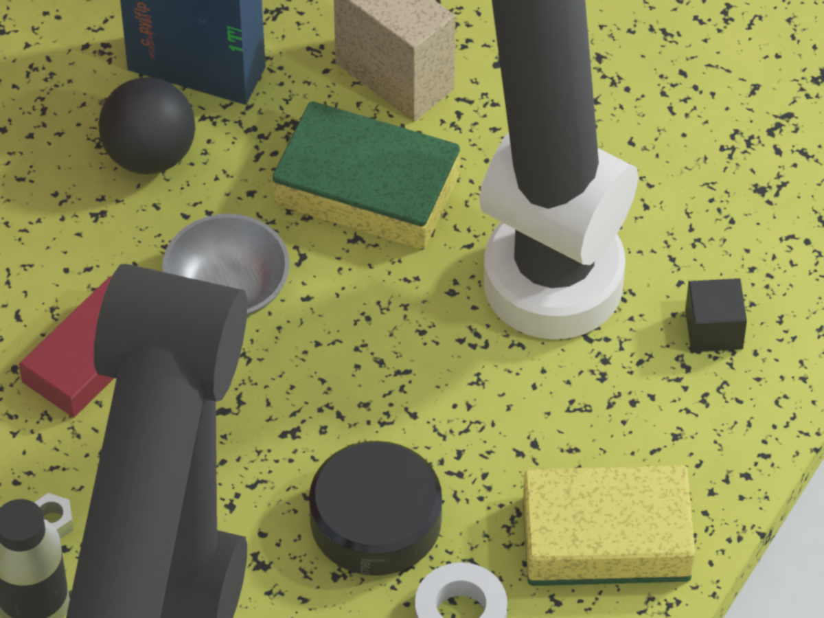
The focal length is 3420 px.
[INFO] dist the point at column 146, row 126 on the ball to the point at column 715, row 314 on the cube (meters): 0.41
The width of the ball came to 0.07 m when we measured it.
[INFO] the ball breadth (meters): 0.07
